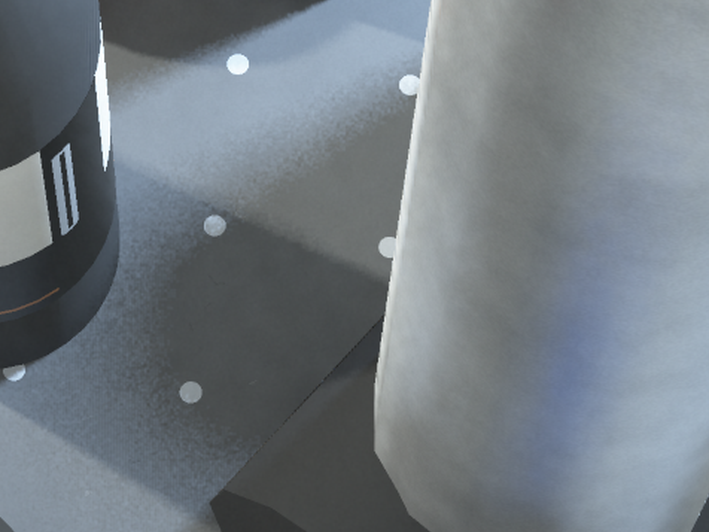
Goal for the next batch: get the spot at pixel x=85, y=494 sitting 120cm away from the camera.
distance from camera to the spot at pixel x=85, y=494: 105.8cm
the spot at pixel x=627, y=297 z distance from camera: 68cm
